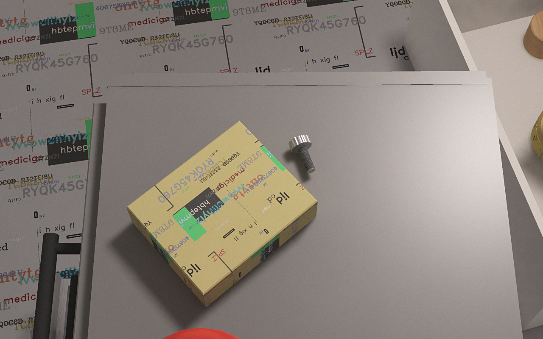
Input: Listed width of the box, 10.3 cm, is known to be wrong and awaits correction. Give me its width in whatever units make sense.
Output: My estimate is 9.3 cm.
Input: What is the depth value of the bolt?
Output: The camera is 60 cm from the bolt.
